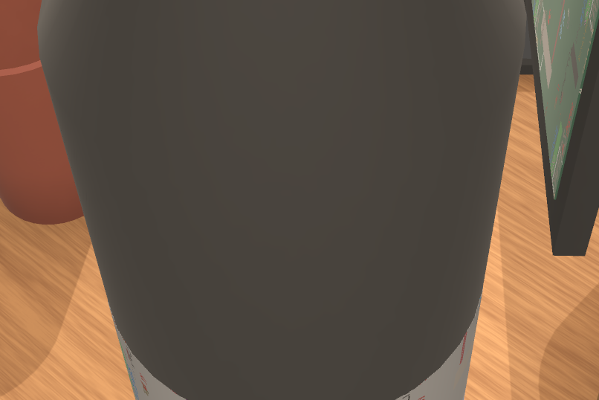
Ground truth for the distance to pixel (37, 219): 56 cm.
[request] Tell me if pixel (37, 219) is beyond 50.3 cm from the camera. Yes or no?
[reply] Yes
